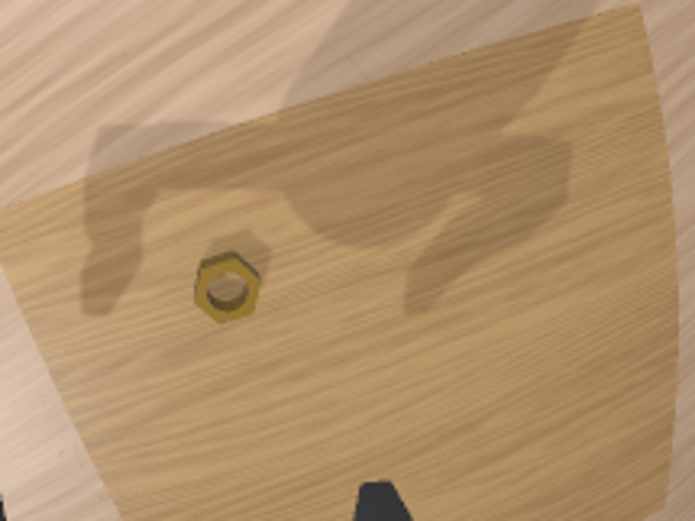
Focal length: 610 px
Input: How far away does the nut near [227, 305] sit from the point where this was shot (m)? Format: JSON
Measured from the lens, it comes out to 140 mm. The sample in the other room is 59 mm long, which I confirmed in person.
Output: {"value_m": 0.14}
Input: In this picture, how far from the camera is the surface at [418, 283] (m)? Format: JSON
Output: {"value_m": 0.155}
